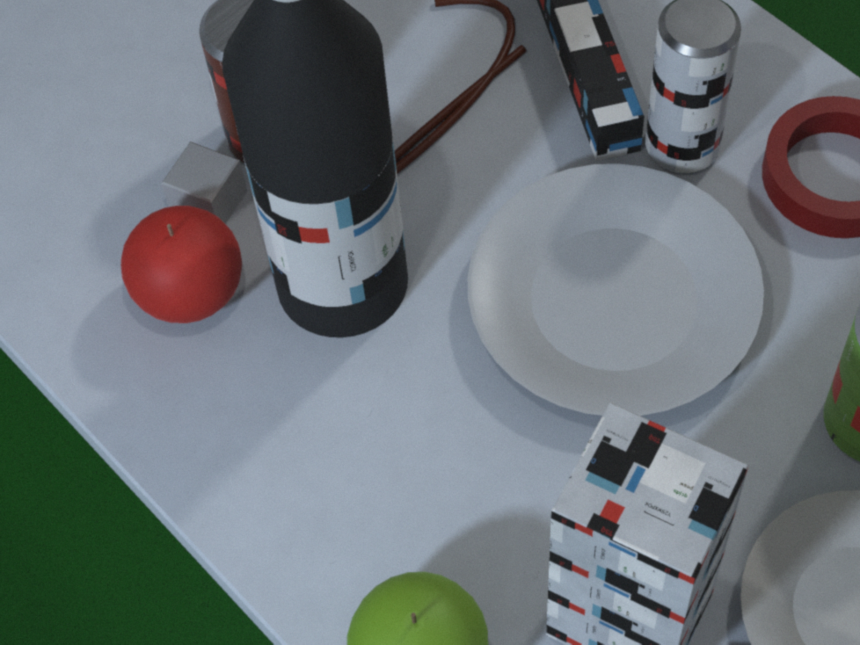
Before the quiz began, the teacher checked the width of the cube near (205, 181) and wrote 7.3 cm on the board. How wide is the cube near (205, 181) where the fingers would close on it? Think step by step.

True size = 7.3 cm (from the question)
There's nothing to calculate: the width is 7.3 cm.
